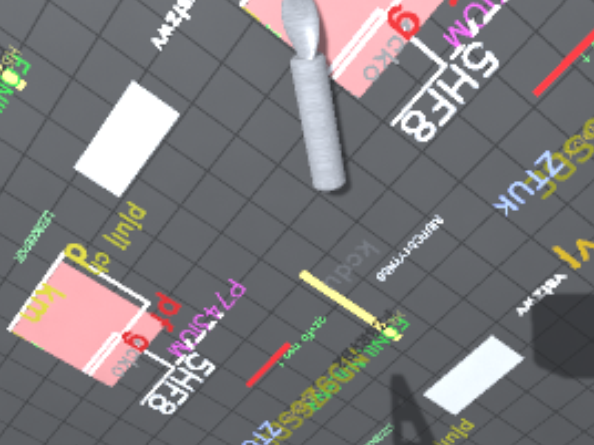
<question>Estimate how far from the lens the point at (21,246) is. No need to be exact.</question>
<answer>32 centimetres</answer>
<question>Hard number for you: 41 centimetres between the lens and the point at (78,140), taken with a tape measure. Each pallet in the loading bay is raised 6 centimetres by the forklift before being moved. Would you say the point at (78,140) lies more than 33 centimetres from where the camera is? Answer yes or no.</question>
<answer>yes</answer>
